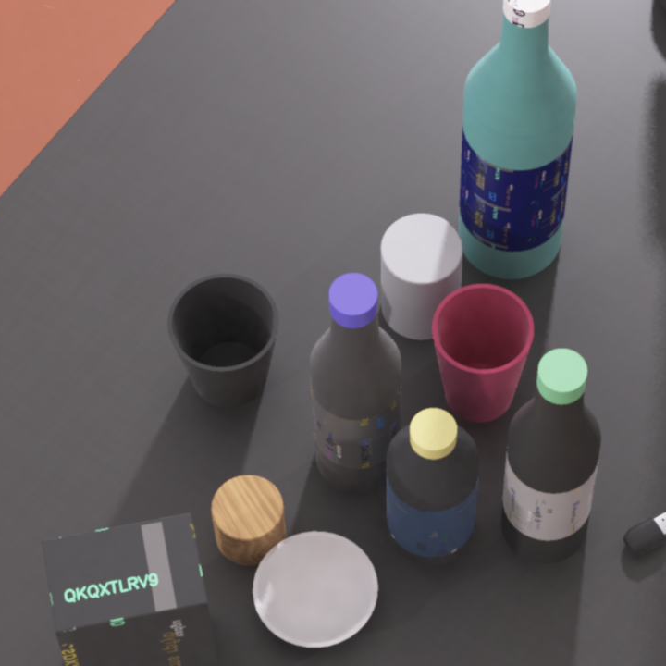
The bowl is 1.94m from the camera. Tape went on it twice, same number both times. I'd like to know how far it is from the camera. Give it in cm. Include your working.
Depth = 194.0 cm (from the question)
Answer: 194.0 cm
